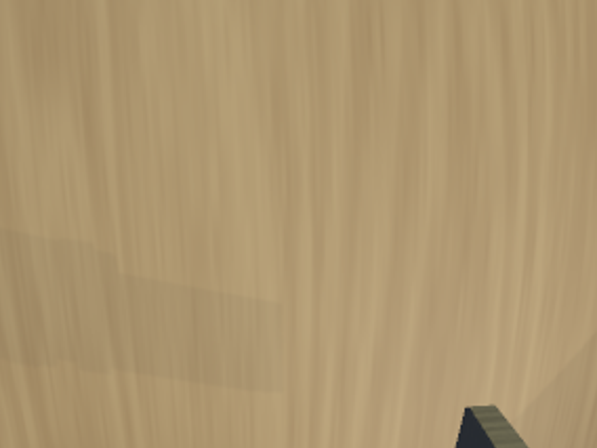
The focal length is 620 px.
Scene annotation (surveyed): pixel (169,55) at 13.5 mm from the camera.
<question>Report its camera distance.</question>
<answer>Roughly 13.5cm. The 13.5 mm figure must have the wrong number or unit.</answer>
